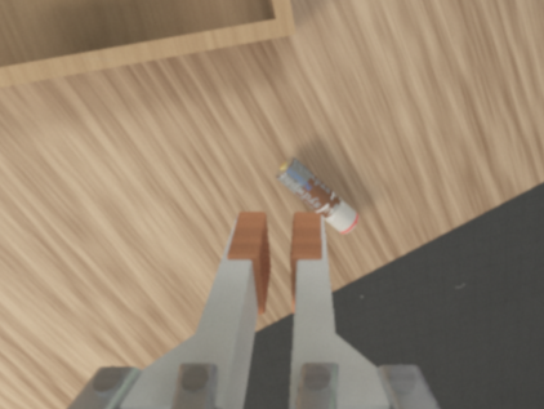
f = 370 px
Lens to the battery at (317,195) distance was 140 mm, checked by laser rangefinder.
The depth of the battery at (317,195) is 140 mm.
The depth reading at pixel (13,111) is 135 mm.
